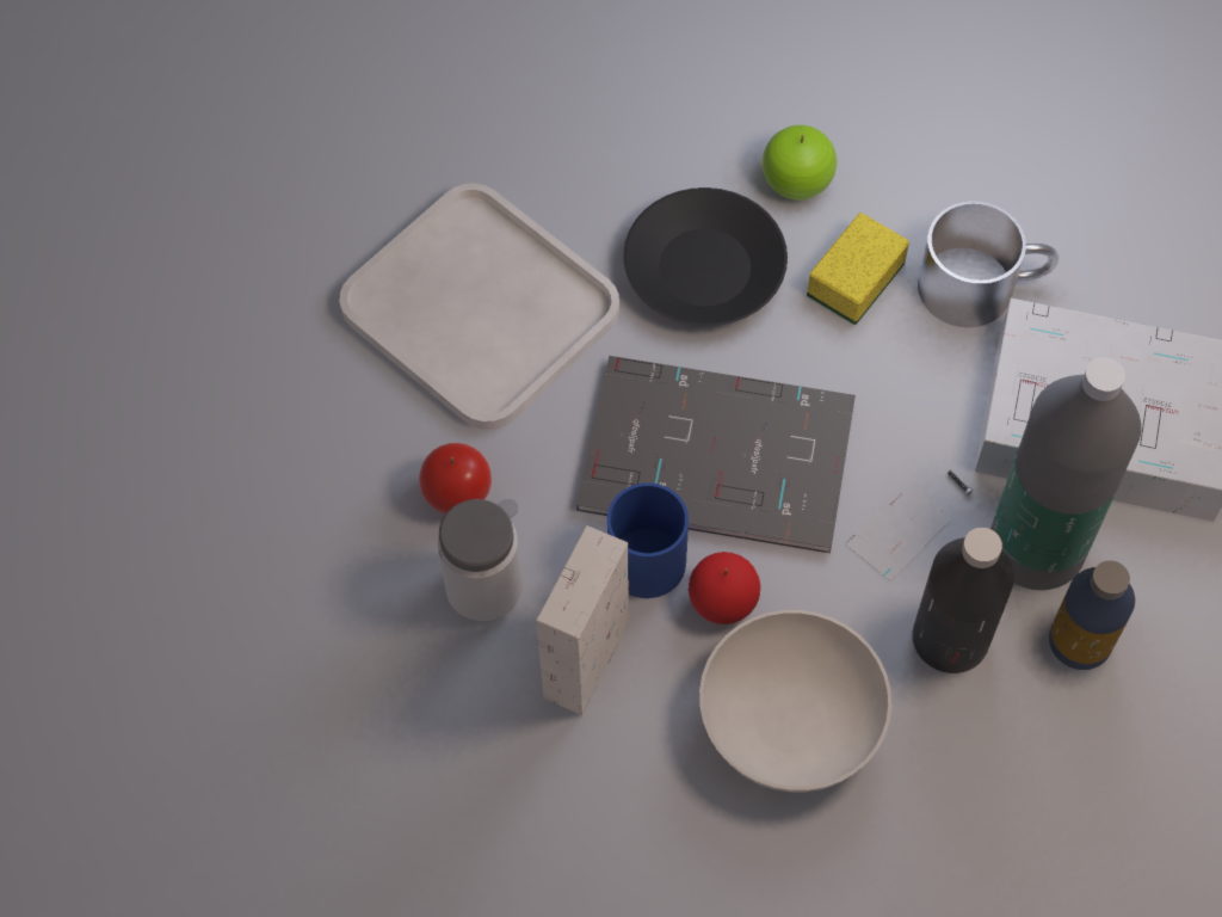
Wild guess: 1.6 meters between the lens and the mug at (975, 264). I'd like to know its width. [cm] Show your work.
Distance from the camera ≈ 199.8 cm
Endpoints: (928, 310), (1016, 221)
Apparent size = √((1016 − 928)² + (310 − 221)²) = 125 px
Focal length ≈ 2120 px
True size = distance from the camera × apparent size / focal length = 199.8 × 125 / 2120 = 11.8 cm
